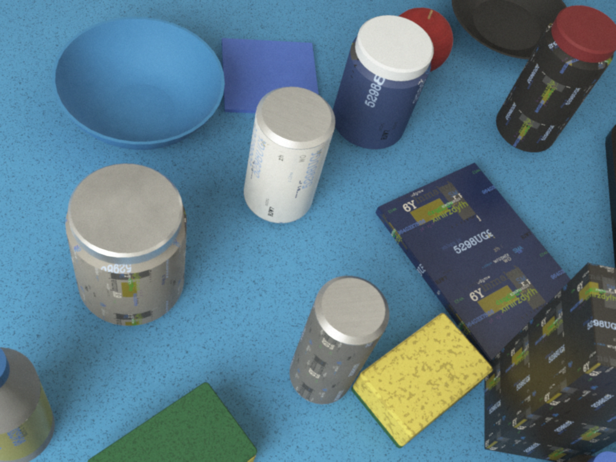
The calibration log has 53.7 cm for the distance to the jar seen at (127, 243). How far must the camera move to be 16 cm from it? 37.7 cm
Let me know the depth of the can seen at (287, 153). approx. 61.1 cm
